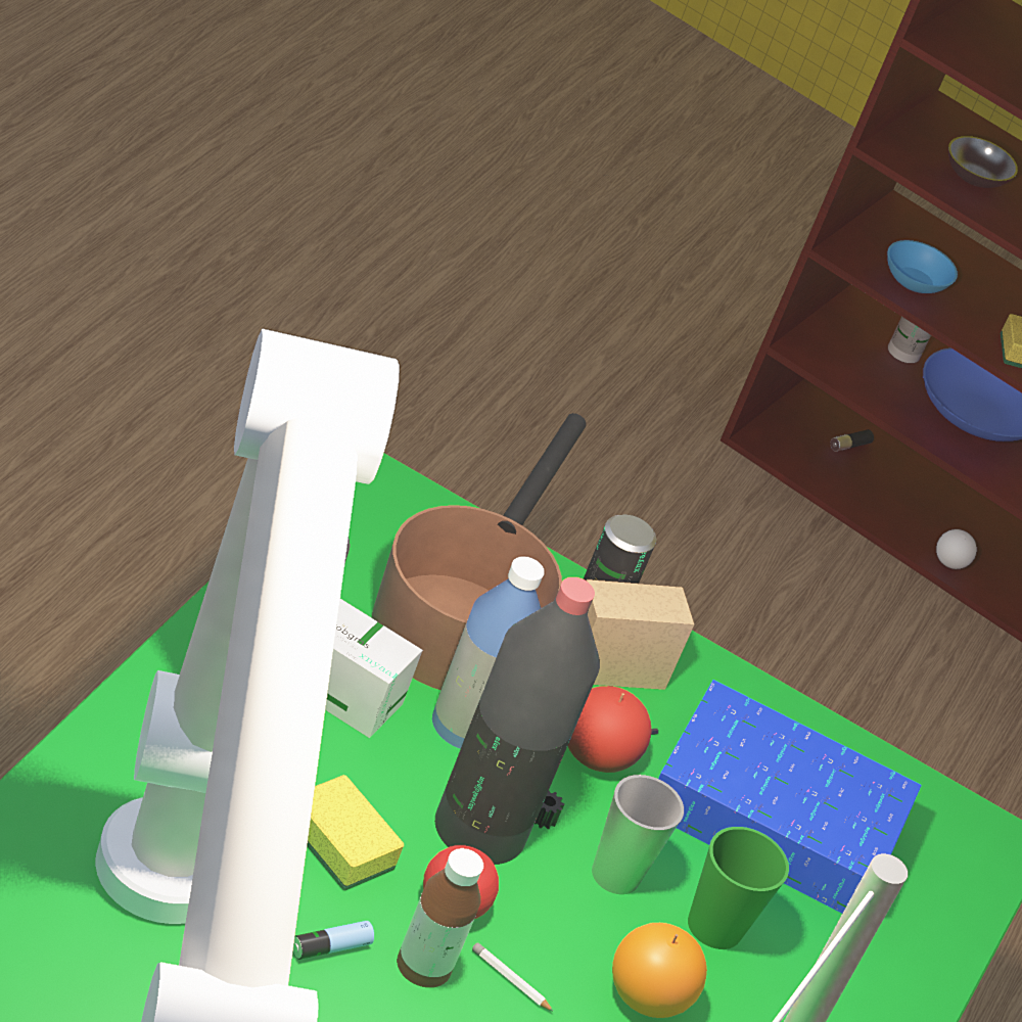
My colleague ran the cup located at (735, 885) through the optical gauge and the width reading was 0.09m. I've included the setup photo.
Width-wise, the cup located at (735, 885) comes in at 0.09m.
